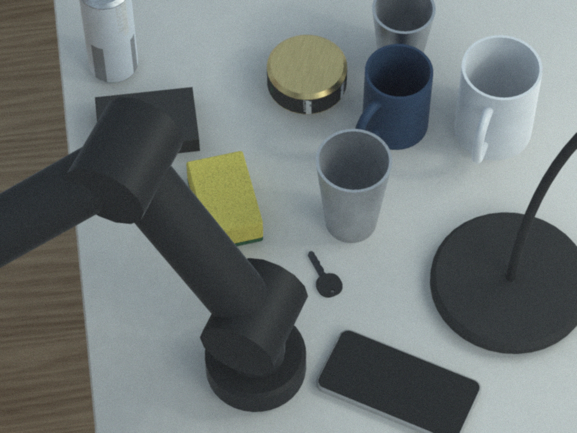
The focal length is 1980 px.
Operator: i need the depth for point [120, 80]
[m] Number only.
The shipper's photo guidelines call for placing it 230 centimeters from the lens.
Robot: 2.11
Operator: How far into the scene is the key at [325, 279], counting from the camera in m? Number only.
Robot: 1.98
